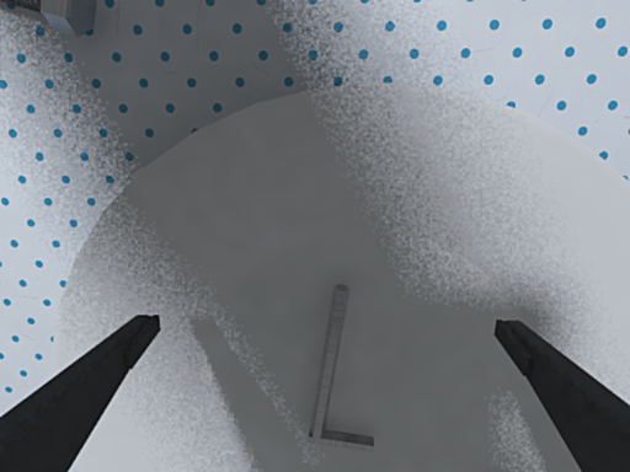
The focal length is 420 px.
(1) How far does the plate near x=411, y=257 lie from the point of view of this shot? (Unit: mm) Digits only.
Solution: 161
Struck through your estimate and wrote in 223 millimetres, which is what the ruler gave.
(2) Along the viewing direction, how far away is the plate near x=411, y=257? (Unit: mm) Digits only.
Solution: 223
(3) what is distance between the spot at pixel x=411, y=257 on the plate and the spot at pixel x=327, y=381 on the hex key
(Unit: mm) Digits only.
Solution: 84
